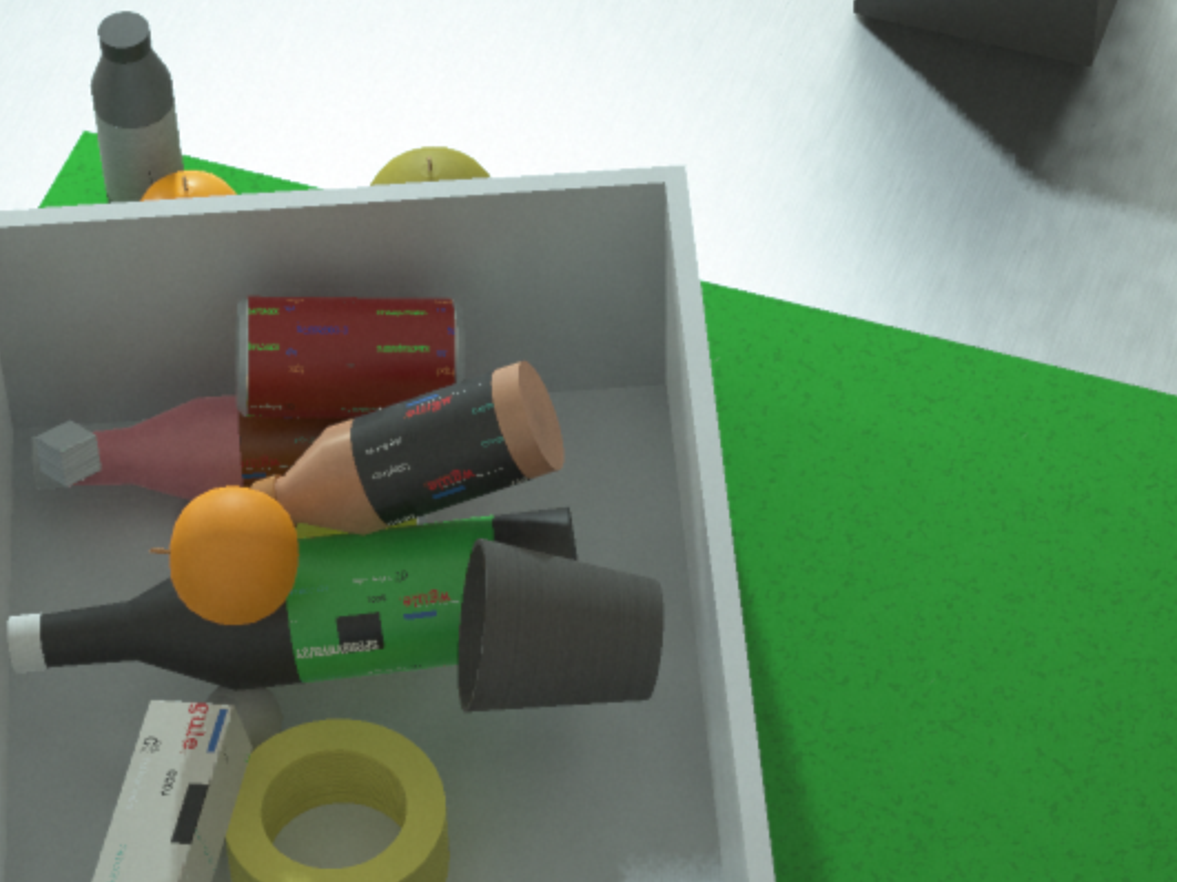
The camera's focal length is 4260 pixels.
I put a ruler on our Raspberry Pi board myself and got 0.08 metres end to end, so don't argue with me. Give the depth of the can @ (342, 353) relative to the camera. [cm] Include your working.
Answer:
True span ≈ 6.5 cm
Edges: (349, 298), (349, 417)
Span in pixels = 417 - 298 = 119 px
Depth = focal length · true span / span in pixels = 4260 · 6.5 / 119 = 232.7 cm
